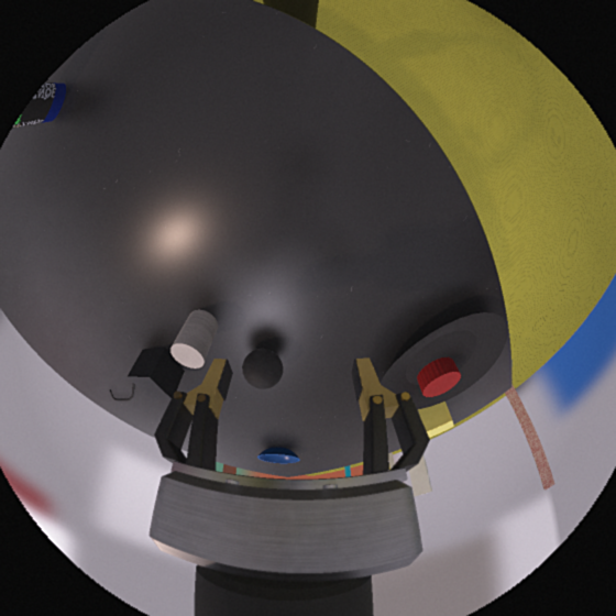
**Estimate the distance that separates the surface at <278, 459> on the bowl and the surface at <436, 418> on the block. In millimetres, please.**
About 376 mm

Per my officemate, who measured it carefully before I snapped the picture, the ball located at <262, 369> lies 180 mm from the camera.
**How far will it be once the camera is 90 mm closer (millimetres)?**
90 mm

